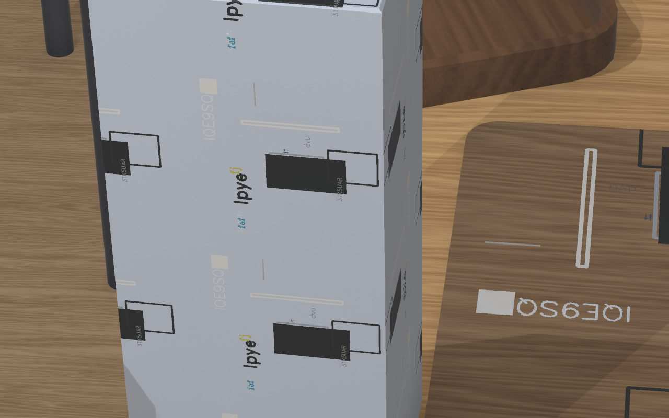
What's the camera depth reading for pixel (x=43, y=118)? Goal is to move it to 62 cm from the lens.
~241.2 cm
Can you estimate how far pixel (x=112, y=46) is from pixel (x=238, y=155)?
~4.5 cm
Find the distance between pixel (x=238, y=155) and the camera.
~65.2 cm
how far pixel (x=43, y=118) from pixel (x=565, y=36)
~153.3 cm
